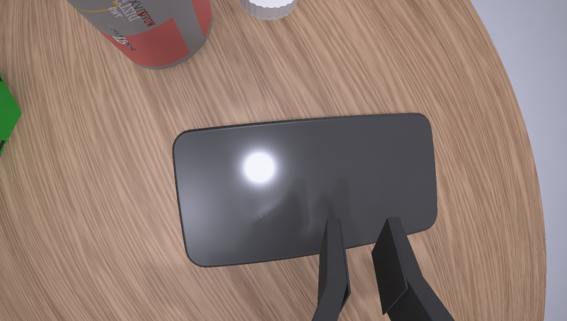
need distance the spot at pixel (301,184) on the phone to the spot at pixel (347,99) Around 5.3 cm
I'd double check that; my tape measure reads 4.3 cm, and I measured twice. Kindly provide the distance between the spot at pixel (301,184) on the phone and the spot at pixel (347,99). 4.3 cm
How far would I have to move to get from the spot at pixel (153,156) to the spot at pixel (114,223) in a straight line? Around 3.6 cm
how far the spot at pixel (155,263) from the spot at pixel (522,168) Around 22.2 cm
